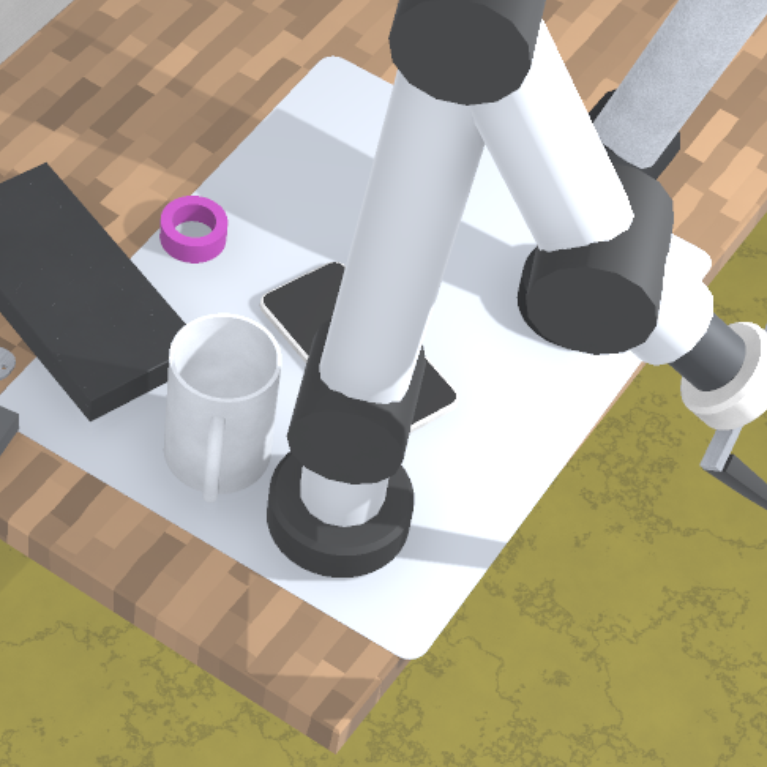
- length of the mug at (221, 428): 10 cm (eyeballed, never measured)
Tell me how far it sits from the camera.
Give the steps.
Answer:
Real size ~ 12.6 cm
Edges: (216, 499), (228, 314)
Size in the image = sqrt((228 - 216)**2 + (499 - 314)**2) = 185 px
Focal length ~ 2520 px
Distance = focal length * real size / size in the image = 2520 * 12.6 / 185 = 171.6 cm
